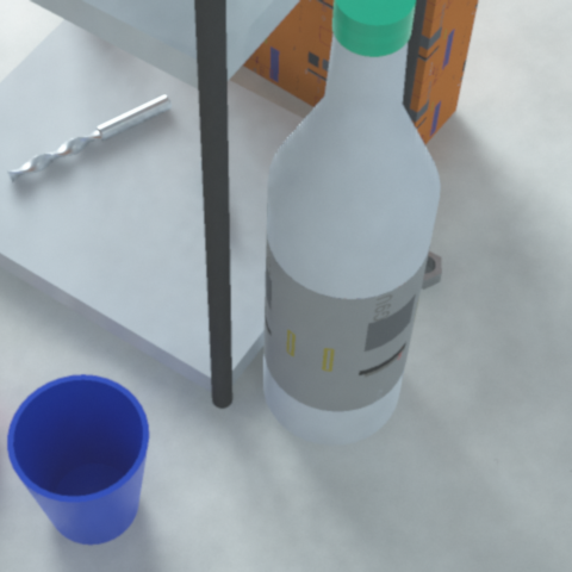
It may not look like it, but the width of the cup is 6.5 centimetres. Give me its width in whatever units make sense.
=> 6.5 centimetres.
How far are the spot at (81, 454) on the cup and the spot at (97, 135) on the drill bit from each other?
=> 20.4 centimetres.
